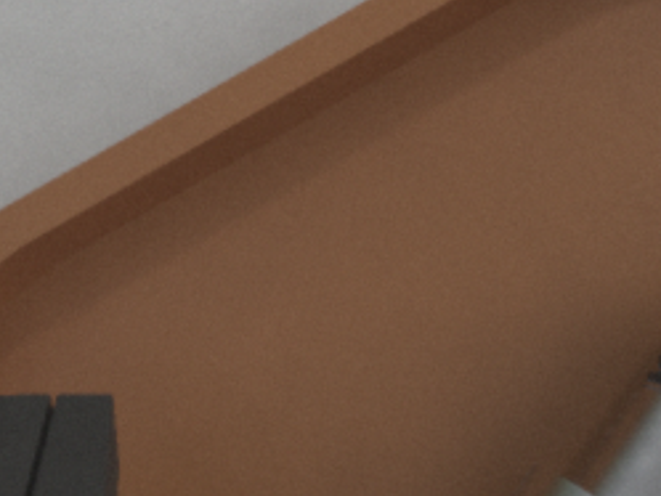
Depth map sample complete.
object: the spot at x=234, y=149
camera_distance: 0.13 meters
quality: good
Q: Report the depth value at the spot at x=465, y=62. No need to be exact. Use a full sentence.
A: The spot at x=465, y=62 sits 0.14 meters from the camera.
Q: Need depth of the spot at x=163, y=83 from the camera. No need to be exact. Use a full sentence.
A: Along the camera's viewing axis, the spot at x=163, y=83 is 0.14 meters out.
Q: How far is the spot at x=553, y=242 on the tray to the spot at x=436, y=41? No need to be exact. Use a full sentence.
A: The vector from the spot at x=553, y=242 on the tray to the spot at x=436, y=41 has a length of 0.03 meters.
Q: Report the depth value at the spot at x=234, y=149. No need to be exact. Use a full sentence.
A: Along the camera's viewing axis, the spot at x=234, y=149 is 0.13 meters out.
